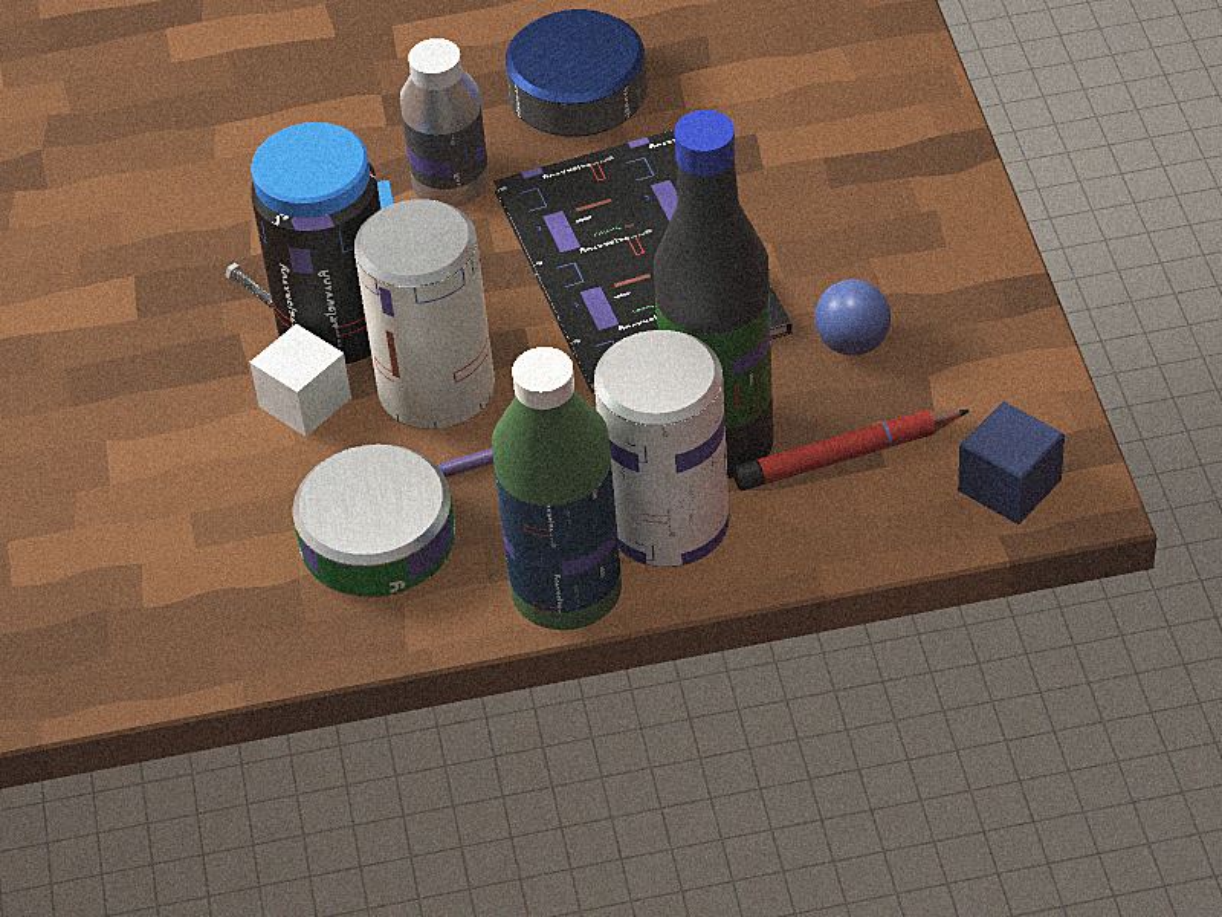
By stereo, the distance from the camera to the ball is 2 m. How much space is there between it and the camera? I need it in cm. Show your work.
Depth = 200.0 cm, as given
So the depth is 200.0 cm.
